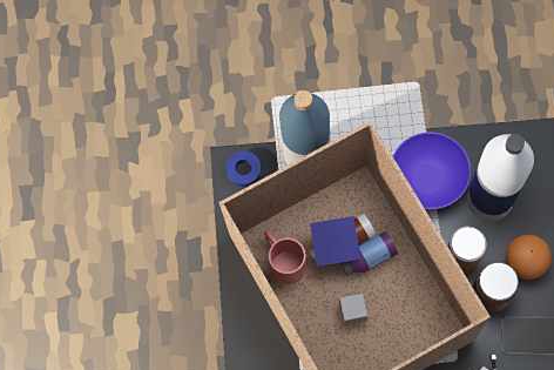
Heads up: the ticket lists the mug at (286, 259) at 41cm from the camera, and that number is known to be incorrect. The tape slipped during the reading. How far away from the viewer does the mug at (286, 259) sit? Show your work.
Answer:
Real span ≈ 6.9 cm
Endpoints: (269, 259), (304, 252)
Span in pixels = √((304 − 269)² + (259 − 252)²) = 36 px
Focal length ≈ 1130 px
Distance from the camera = focal length × real span / span in pixels = 1130 × 6.9 / 36 = 216.6 cm
